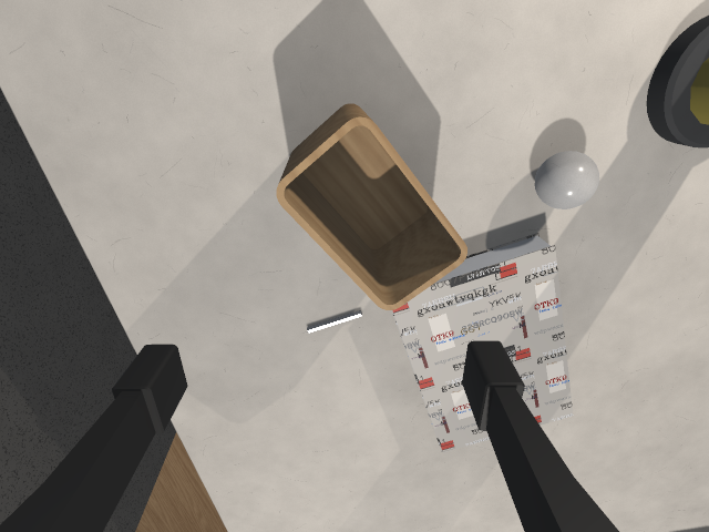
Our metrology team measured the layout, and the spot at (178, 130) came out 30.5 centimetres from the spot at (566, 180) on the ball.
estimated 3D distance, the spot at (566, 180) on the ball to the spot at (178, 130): 30.5 centimetres
